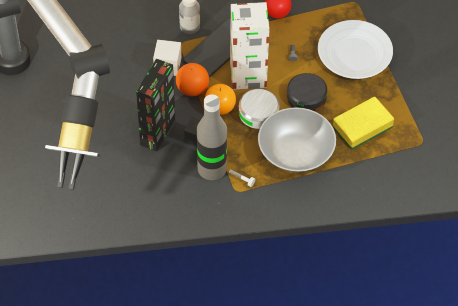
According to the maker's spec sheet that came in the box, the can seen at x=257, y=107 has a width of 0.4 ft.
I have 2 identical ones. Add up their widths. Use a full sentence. That would be 0.8 ft.
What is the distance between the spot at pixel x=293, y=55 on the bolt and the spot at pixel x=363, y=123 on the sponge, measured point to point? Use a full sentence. The vector from the spot at pixel x=293, y=55 on the bolt to the spot at pixel x=363, y=123 on the sponge has a length of 1.1 ft.
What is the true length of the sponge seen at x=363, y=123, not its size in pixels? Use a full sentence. The overall length of the sponge seen at x=363, y=123 works out to 0.5 ft.
